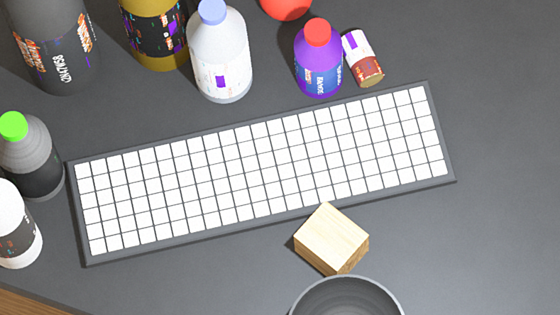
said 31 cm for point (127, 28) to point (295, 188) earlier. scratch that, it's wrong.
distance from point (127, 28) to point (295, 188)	27 cm
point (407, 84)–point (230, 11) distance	24 cm
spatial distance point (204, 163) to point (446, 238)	29 cm
